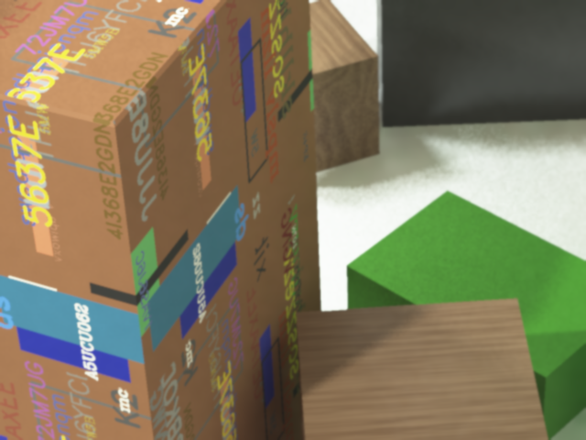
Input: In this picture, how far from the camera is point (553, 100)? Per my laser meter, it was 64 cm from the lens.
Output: 64 cm
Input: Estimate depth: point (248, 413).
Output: ~47.8 cm
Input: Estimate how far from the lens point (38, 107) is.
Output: ~37.5 cm
